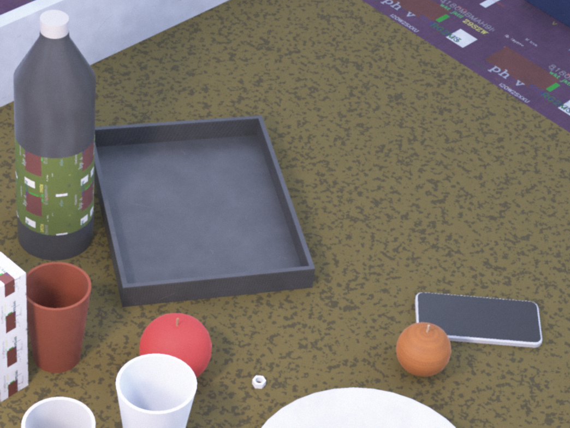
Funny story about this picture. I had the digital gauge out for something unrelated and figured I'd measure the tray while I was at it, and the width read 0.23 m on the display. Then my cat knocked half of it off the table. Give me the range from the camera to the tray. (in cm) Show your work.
True span = 23.0 cm (from the question)
Edge pixels: (102, 217), (290, 198)
Apparent span = √((290 - 102)² + (217 - 198)²) = 189 px
Focal length ≈ 1600 px
Distance = focal length × true span / apparent span = 1600 × 23.0 / 189 = 194.7 cm
